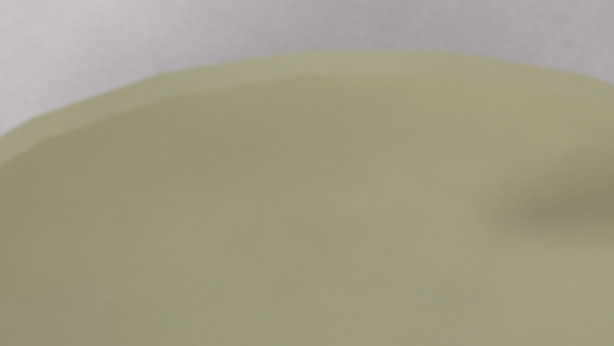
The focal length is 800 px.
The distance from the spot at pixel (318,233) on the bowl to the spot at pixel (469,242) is 2.7cm.
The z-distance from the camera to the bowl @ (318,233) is 14cm.
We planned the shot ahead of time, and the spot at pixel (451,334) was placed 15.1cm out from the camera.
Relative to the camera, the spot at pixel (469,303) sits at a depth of 14.7cm.
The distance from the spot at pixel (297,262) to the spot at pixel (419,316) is 2.6cm.
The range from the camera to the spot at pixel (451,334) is 15.1cm.
